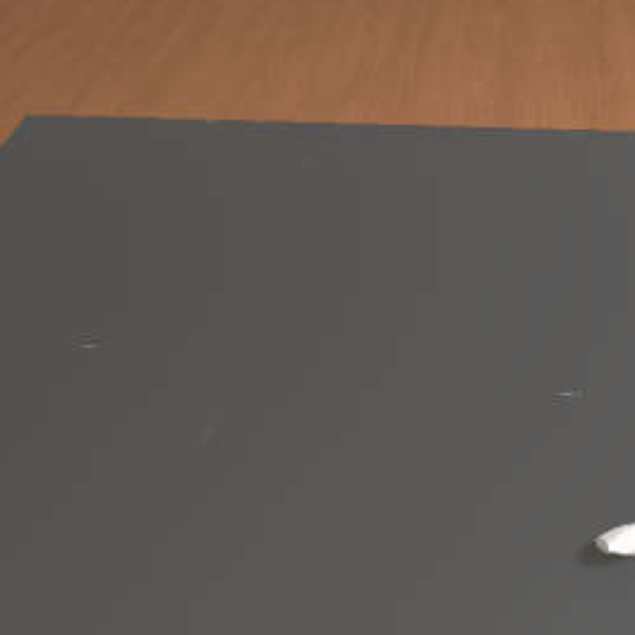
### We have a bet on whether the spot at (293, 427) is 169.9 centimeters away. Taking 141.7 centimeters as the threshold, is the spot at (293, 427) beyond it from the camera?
no

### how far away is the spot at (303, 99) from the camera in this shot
around 193.4 centimeters

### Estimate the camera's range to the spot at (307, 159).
around 43 centimeters

